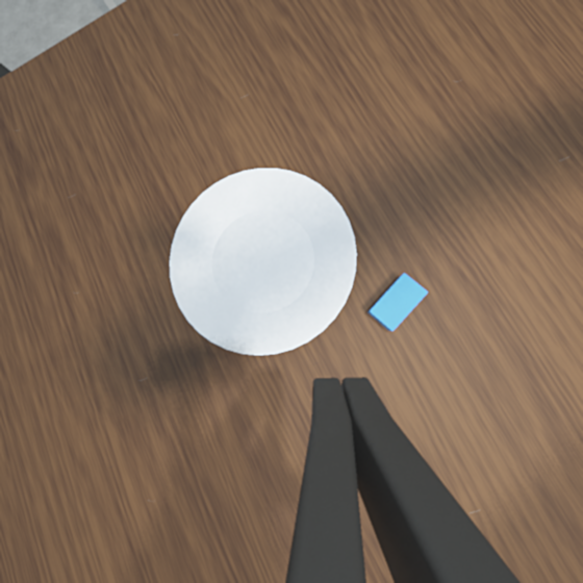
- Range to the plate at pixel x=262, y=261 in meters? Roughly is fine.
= 0.34
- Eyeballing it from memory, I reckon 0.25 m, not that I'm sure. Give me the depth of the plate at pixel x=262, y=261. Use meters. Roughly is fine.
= 0.34
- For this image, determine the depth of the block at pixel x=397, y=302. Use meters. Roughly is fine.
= 0.3
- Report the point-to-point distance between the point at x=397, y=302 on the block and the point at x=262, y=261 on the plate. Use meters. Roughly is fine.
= 0.15
